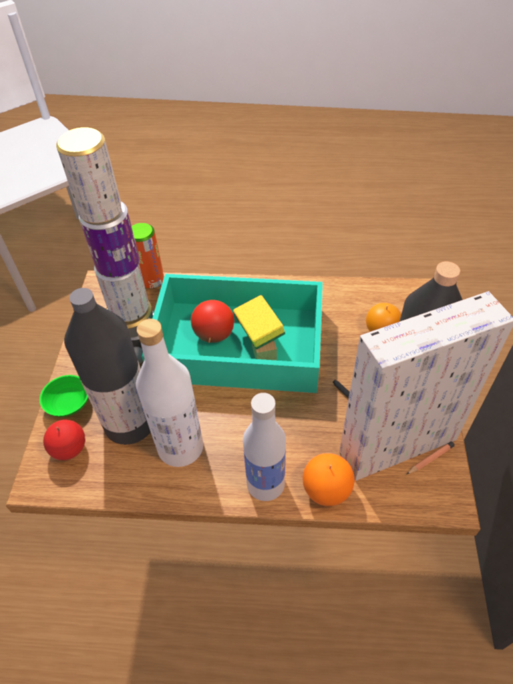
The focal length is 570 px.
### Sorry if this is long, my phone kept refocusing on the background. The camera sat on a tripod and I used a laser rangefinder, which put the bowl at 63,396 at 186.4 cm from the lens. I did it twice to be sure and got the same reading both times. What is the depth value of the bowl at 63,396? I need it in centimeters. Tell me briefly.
It's 186.4 cm.

